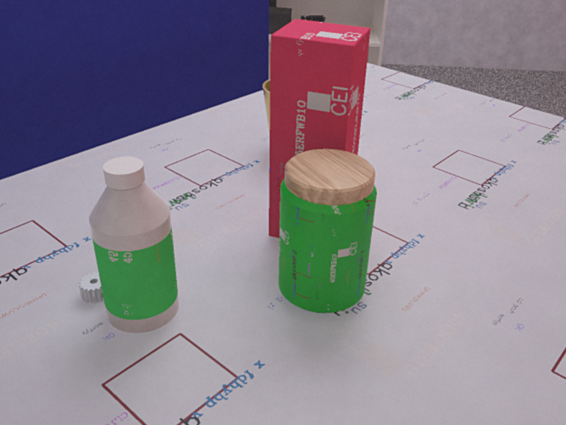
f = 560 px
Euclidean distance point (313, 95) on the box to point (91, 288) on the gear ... 10.5 inches.
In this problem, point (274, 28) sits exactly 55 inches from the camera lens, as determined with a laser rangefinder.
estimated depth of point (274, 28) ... 55 inches.
